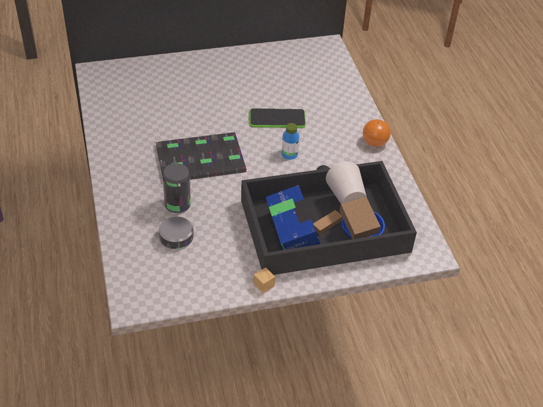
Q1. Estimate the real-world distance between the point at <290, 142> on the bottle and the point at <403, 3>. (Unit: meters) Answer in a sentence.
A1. I get 2.02 m.

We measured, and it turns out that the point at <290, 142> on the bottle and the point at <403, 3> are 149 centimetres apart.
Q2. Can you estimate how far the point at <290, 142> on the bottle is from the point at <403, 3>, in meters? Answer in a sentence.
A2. I get 1.49 m.

